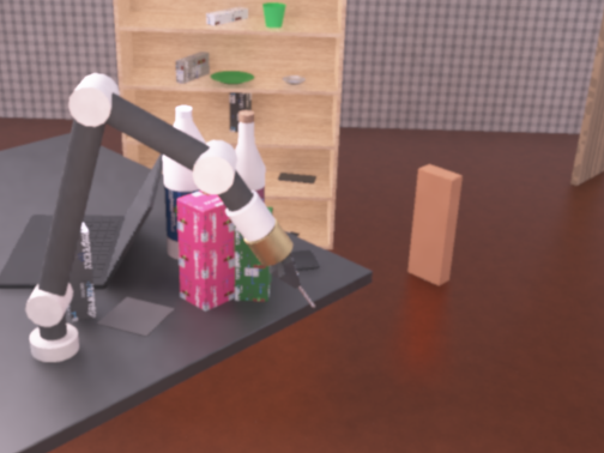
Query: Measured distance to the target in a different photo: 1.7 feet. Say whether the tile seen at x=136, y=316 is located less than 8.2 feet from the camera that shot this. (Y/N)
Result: Y.
